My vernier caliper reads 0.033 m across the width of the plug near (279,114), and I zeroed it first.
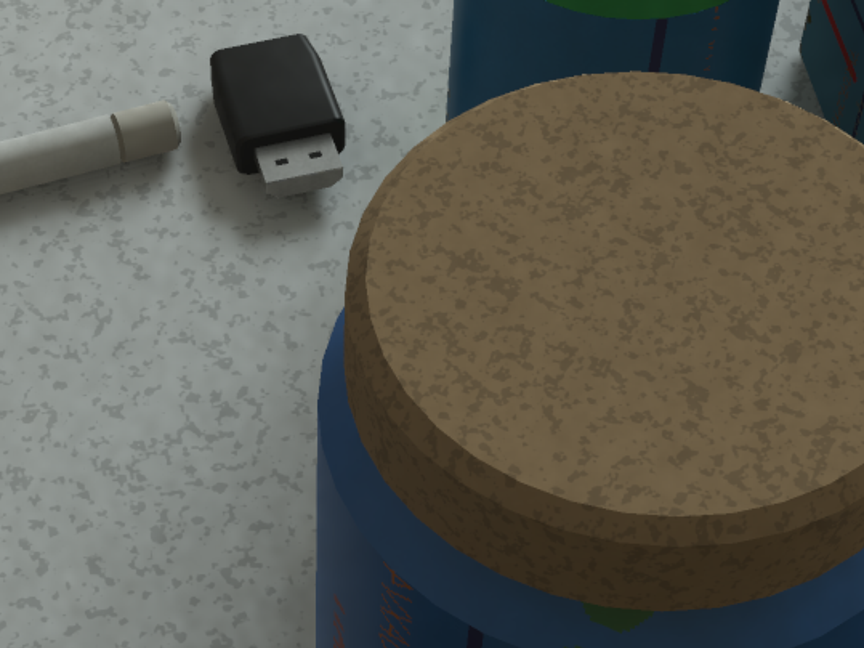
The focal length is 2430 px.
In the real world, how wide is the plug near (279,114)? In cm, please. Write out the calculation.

Physical size ≈ 3.3 cm (as stated)
So the width is 3.3 cm.
